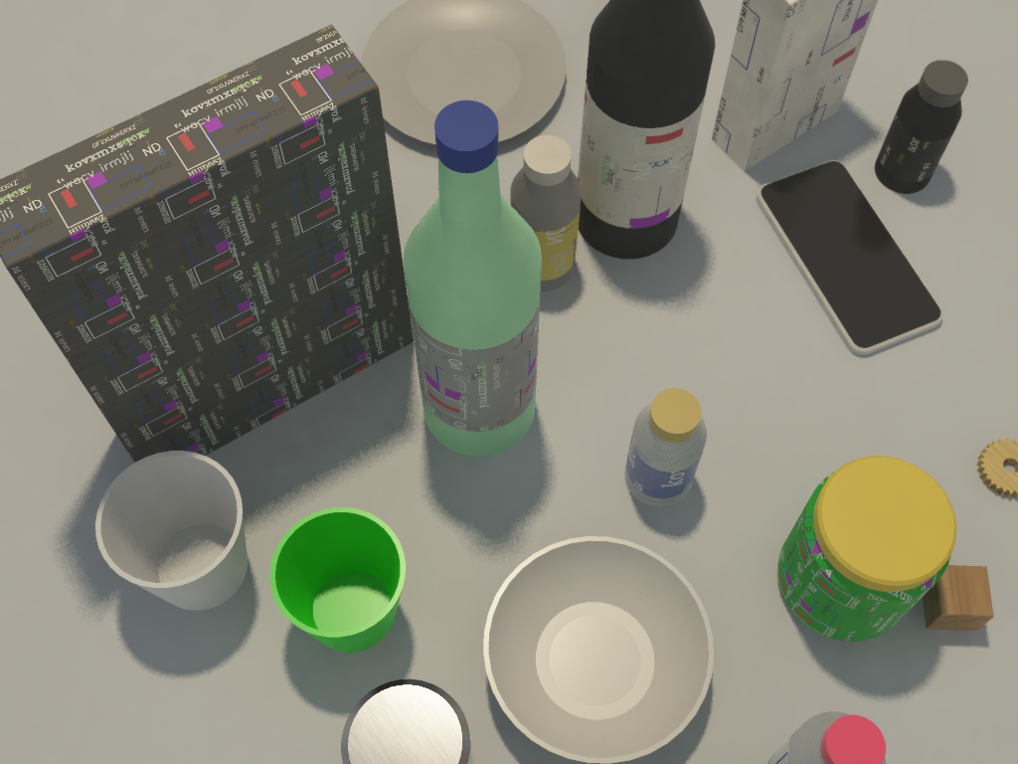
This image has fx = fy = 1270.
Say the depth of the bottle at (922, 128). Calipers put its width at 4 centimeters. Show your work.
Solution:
Actual size = 4.0 cm, as given
Endpoints: (896, 114), (950, 138)
Apparent size = √((950 - 896)² + (138 - 114)²) = 59 px
Depth = focal length × actual size / apparent size = 1270 × 4.0 / 59 = 86.1 cm
